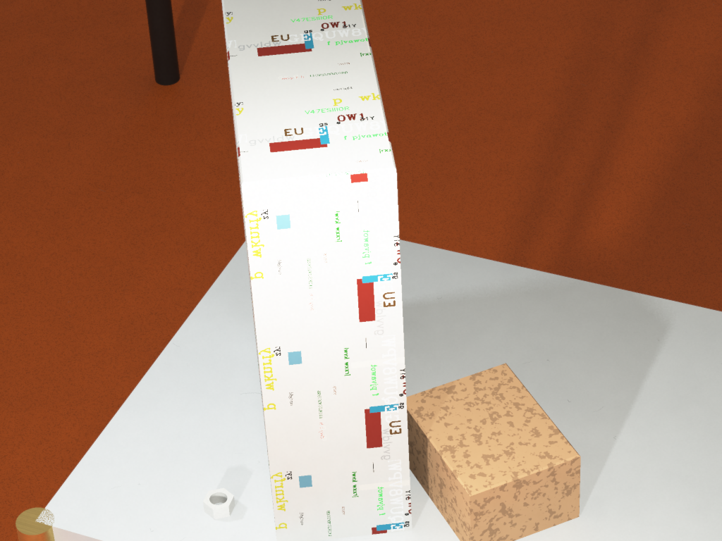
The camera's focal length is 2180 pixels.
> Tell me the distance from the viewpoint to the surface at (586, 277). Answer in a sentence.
The surface at (586, 277) is at a depth of 213.7 centimeters.
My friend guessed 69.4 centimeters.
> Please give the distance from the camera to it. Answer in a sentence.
The camera is separated from the surface at (586, 277) by 213.7 centimeters.
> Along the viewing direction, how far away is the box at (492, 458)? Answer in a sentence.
The box at (492, 458) is at a depth of 98.4 centimeters.
